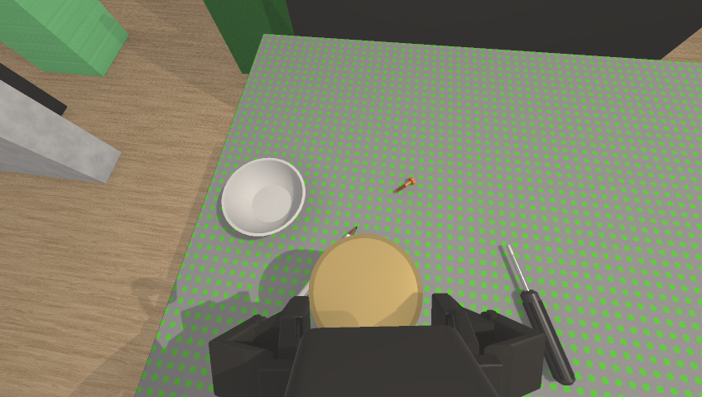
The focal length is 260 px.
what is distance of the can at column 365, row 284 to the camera ~0.164m
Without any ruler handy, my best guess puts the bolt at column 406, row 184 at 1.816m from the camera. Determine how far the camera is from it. ~0.3m
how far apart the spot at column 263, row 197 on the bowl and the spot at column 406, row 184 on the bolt ~0.168m
